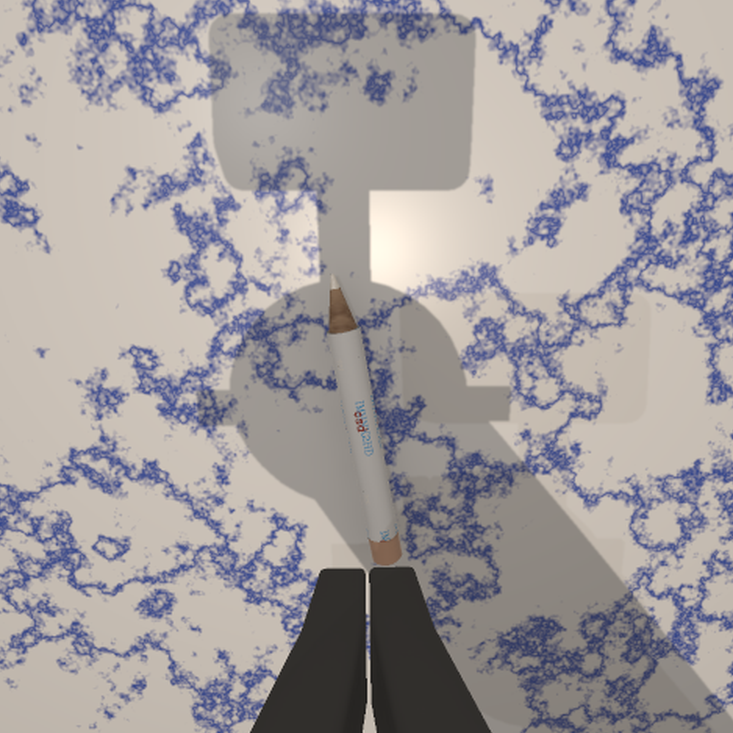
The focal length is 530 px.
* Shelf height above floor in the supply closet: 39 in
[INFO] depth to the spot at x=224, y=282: 8 in
